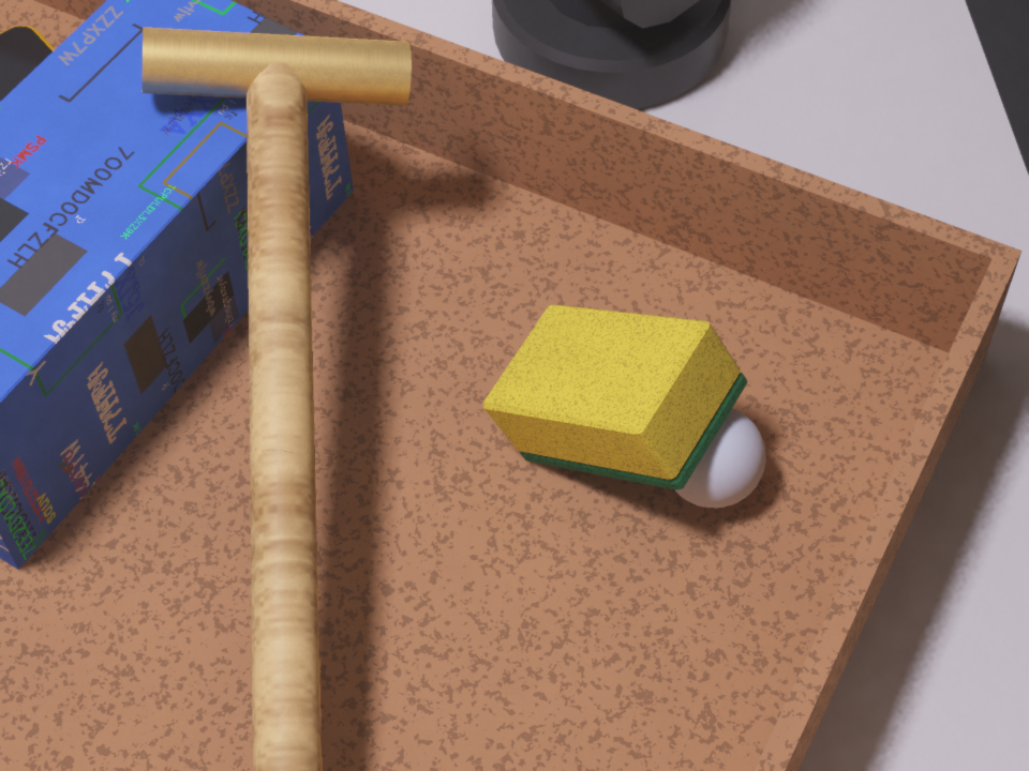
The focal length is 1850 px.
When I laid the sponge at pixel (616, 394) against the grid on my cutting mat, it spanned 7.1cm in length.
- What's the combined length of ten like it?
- 71cm.
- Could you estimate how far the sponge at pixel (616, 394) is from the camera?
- 53.4cm.
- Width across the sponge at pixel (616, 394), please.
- 4.9cm.
